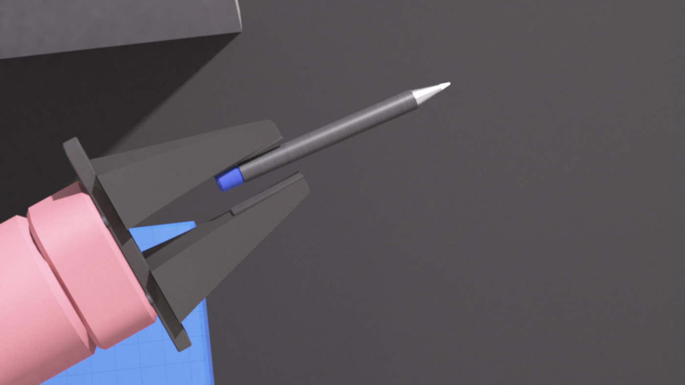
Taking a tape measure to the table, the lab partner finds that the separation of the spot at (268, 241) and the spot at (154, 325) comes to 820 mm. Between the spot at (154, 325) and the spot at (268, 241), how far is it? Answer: 820 mm
